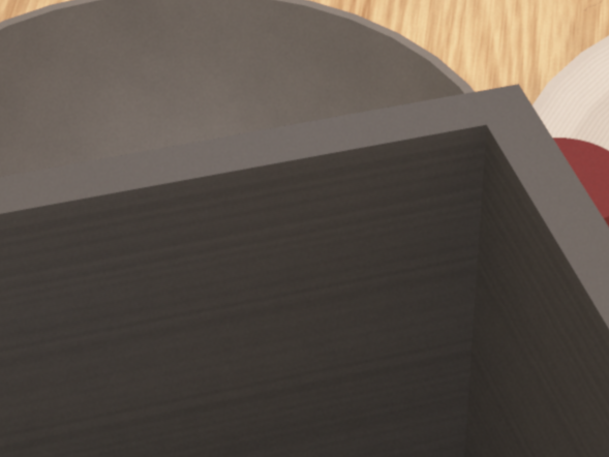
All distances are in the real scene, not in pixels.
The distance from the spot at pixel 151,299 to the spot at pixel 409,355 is 5.4 centimetres.
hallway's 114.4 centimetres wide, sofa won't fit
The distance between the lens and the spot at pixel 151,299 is 42.3 centimetres.
